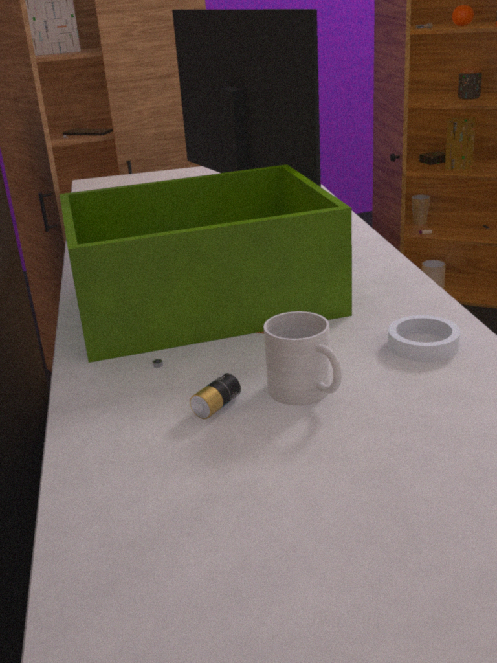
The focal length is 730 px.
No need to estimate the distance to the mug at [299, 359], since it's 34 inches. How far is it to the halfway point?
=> 17 inches.
